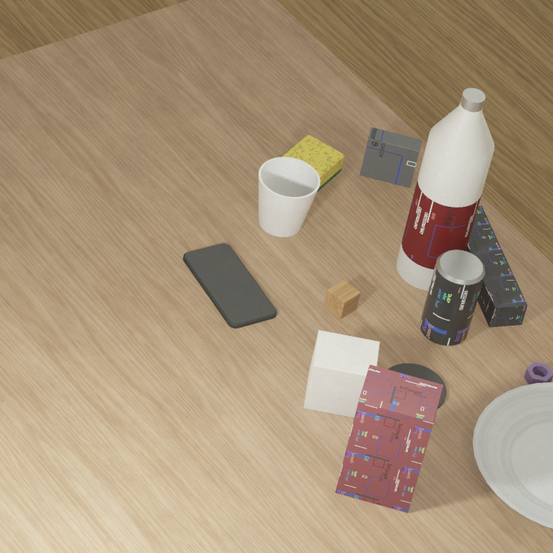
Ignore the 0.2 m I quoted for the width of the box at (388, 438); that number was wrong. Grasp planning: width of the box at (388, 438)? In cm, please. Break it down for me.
Depth ≈ 307.0 cm
Edge pixels: (352, 428), (426, 449)
Span in pixels = √((426 − 352)² + (449 − 428)²) = 77 px
Focal length ≈ 2530 px
True span = depth × span in pixels ÷ focal length = 307.0 × 77 ÷ 2530 = 9.3 cm
